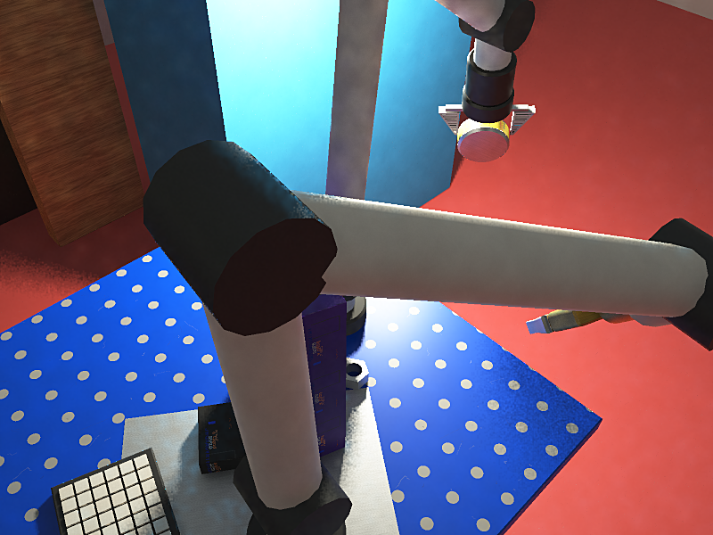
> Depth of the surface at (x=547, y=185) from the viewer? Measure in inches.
about 94.6 inches
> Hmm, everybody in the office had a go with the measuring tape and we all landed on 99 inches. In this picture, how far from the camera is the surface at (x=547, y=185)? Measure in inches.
99 inches
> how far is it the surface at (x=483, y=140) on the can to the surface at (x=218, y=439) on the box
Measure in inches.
about 25.6 inches
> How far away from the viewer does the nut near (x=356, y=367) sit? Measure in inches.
about 41 inches
